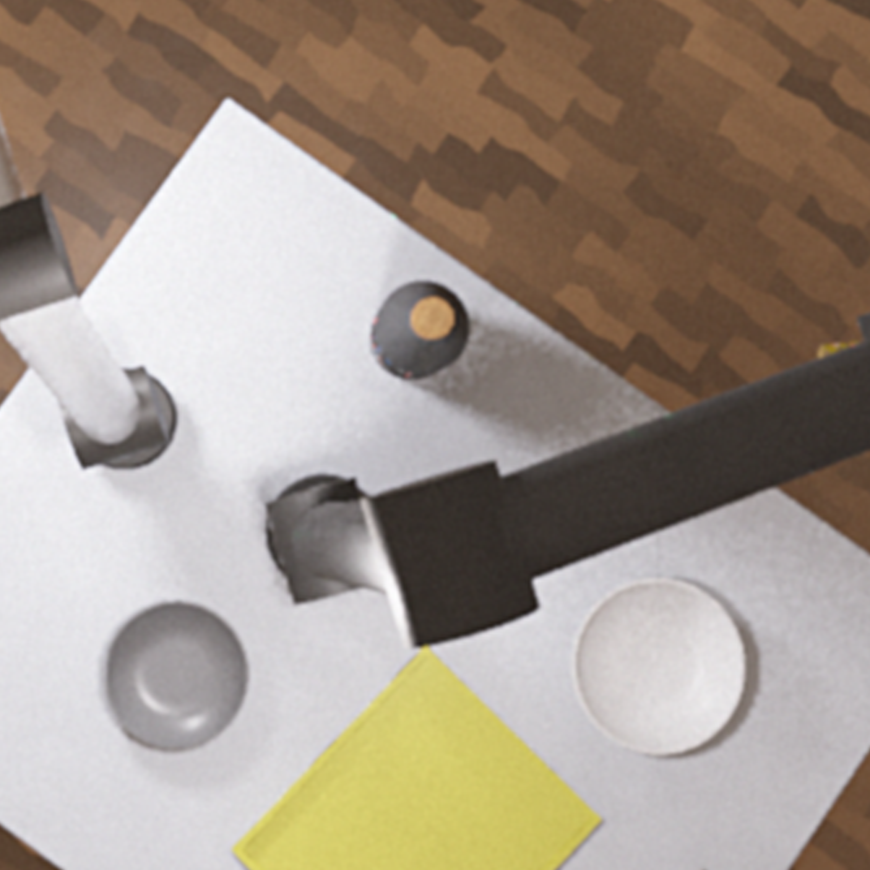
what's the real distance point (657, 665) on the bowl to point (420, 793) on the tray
Approximately 0.24 m.
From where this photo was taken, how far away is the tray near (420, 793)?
Approximately 1.7 m.
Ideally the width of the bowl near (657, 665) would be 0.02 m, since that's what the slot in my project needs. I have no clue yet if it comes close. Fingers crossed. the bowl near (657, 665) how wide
Approximately 0.15 m.
